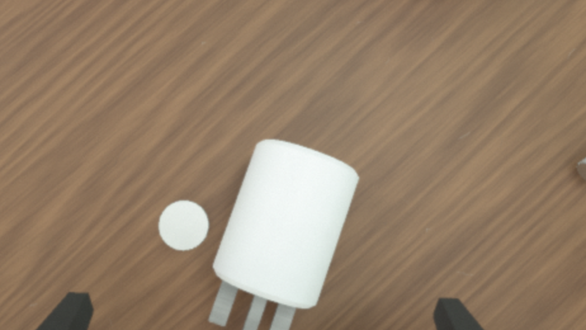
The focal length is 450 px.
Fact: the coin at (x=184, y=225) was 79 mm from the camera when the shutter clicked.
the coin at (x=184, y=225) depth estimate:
79 mm
